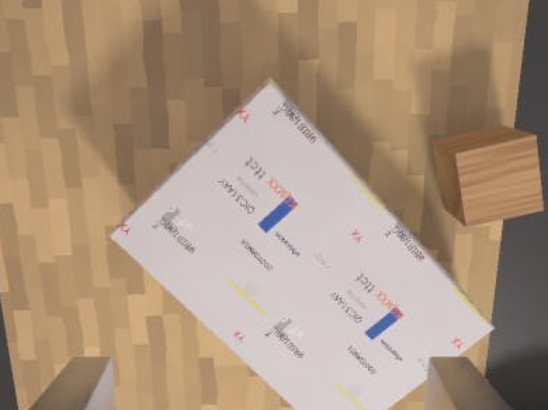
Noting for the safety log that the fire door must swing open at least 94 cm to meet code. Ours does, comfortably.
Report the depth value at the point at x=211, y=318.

21.5 cm

